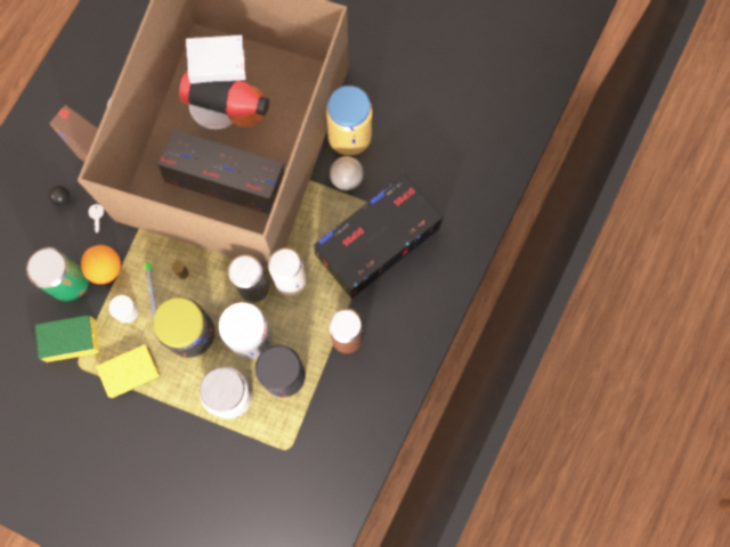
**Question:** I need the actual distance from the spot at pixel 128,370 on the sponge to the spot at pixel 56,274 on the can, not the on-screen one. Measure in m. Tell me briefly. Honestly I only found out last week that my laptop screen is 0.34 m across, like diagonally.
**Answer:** About 0.2 m.

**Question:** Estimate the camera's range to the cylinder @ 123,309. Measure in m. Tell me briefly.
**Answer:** Somewhere near 1.54 m.

